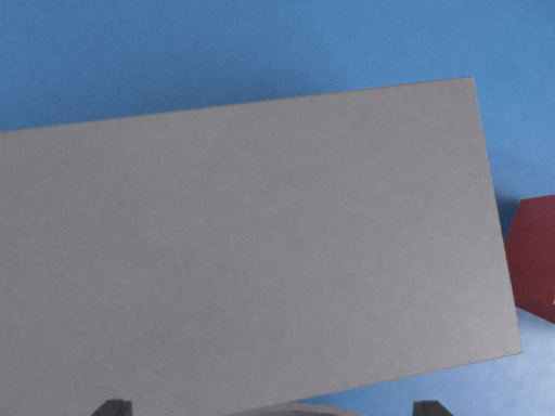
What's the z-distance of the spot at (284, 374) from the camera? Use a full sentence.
Along the camera's viewing axis, the spot at (284, 374) is 184 mm out.
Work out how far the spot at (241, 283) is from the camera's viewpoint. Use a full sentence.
The depth at the spot at (241, 283) is 185 mm.
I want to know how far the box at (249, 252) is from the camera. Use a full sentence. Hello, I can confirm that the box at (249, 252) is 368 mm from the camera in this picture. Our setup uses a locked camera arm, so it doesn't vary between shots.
Measured from the camera, the box at (249, 252) is 368 mm away.
